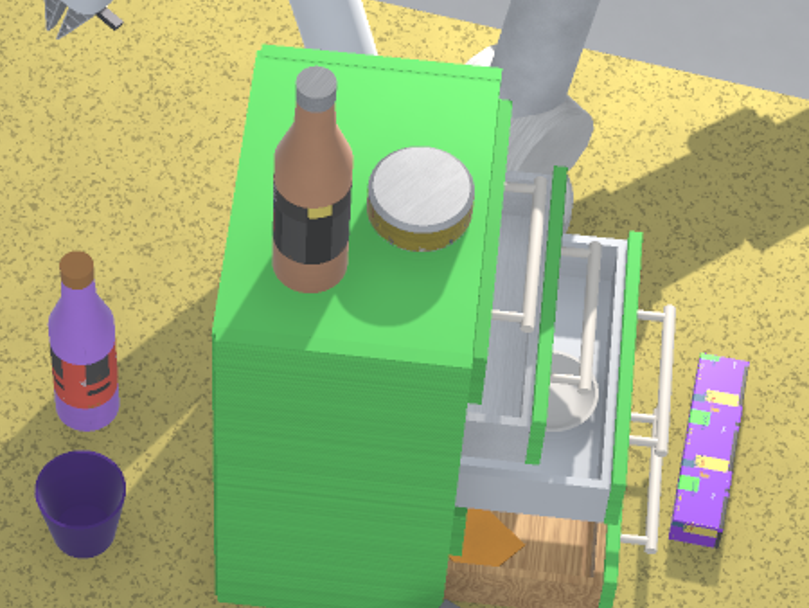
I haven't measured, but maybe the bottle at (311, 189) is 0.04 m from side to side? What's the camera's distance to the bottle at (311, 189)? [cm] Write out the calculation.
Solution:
Physical size: about 5.8 cm
Endpoints: (273, 179), (351, 180)
Size in pixels = sqrt((351 - 273)^2 + (180 - 179)^2) = 78 px
Focal length: about 2970 px
Distance from the camera = focal length * physical size / size in pixels = 2970 * 5.8 / 78 = 220.8 cm
